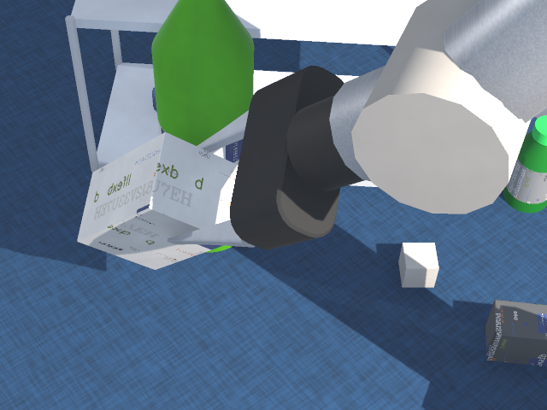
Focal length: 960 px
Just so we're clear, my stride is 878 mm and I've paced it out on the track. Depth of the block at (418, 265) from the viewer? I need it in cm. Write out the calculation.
Actual span ≈ 3.7 cm
Edges: (399, 265), (438, 265)
Span in pixels = 438 - 399 = 39 px
Depth = focal length * actual span / span in pixels = 960 * 3.7 / 39 = 91.1 cm
